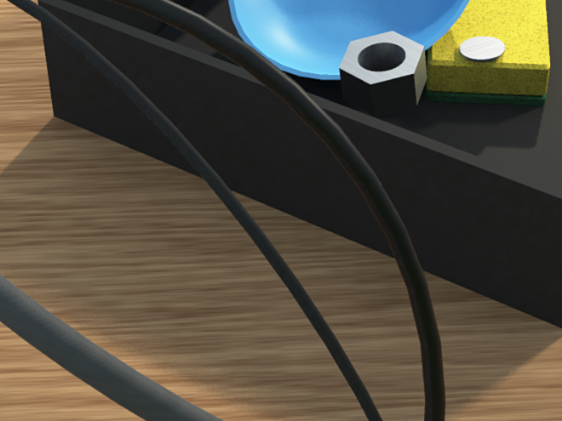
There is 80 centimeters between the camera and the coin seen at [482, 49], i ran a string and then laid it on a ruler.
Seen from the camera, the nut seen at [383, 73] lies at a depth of 75.4 centimeters.
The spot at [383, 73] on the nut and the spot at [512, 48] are 9 centimeters apart.
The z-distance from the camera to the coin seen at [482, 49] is 80 centimeters.
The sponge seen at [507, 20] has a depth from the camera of 82.5 centimeters.
